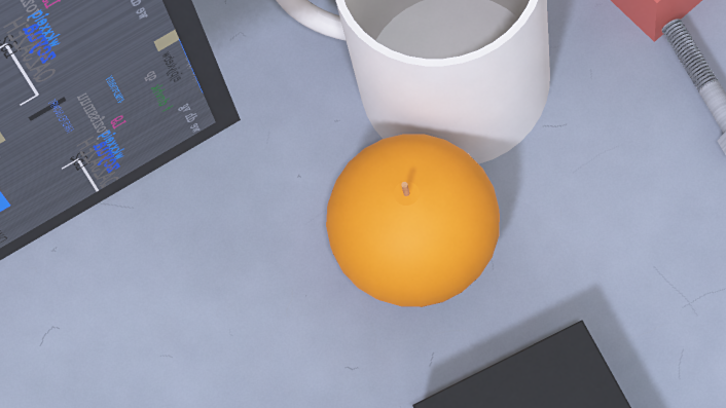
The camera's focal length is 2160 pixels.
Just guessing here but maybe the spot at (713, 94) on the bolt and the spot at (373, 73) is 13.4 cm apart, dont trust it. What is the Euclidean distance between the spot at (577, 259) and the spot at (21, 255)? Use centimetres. 24.2 cm.
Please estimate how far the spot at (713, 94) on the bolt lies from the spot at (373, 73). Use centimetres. 15.6 cm.
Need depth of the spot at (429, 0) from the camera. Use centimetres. 96.1 cm.
